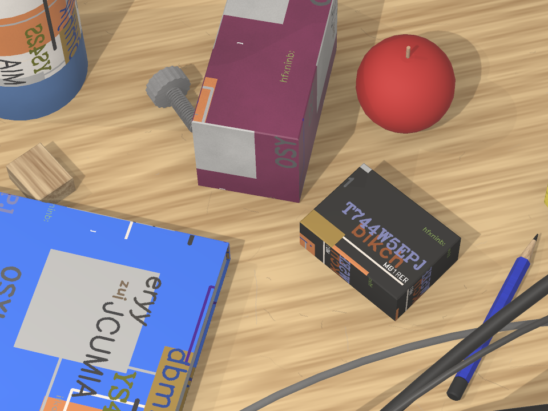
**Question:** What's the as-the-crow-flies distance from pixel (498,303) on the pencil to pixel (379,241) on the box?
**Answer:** Roughly 8 centimeters.

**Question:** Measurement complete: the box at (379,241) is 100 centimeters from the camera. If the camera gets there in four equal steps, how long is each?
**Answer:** That would be 25 centimeters.

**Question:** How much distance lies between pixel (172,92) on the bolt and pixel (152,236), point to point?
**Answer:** 11 centimeters

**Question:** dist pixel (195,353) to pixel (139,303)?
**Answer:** I get 4 centimeters.

